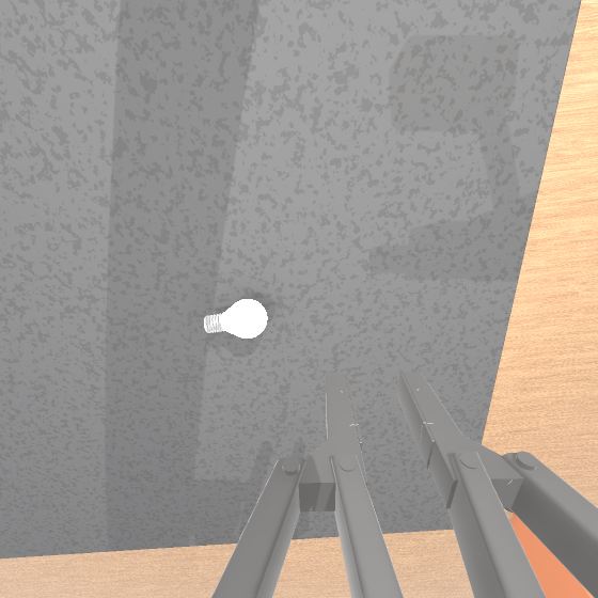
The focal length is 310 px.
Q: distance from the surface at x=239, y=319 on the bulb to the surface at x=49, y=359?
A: 186 millimeters
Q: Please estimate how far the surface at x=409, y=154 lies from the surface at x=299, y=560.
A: 2542 millimeters
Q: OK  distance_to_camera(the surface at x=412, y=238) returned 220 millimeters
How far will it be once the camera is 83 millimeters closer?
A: 137 millimeters
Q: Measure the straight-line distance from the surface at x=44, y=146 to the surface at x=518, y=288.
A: 1340 millimeters
